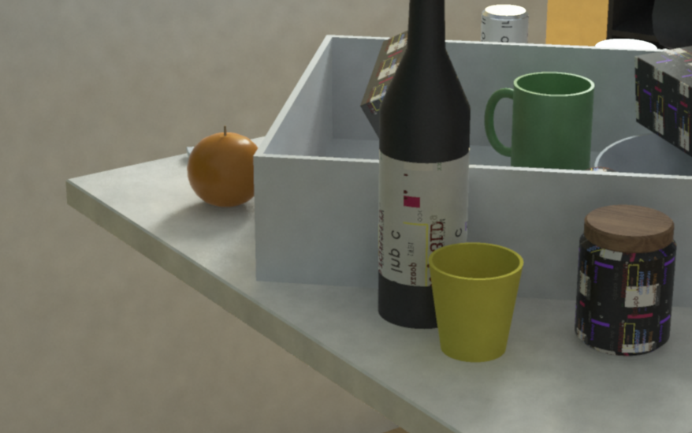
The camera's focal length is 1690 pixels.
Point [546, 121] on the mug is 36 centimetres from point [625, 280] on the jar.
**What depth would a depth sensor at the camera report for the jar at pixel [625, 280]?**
about 134 centimetres

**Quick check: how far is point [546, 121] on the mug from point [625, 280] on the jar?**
36 centimetres

